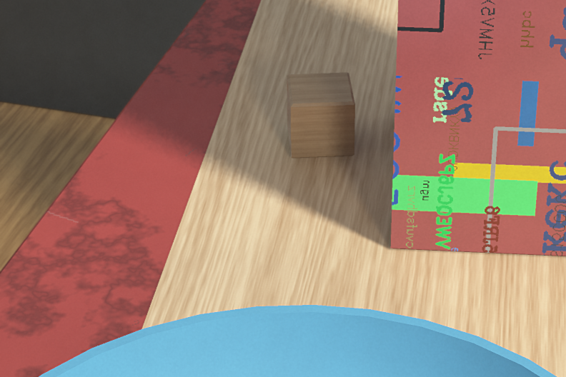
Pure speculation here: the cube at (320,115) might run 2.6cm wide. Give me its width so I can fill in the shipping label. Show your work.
Distance from the camera ~ 52.5 cm
Edge pixels: (287, 116), (355, 114)
Apparent span = sqrt((355 - 287)**2 + (116 - 114)**2) = 68 px
Focal length ~ 1590 px
Actual span = distance from the camera * apparent span / focal length = 52.5 * 68 / 1590 = 2.2 cm
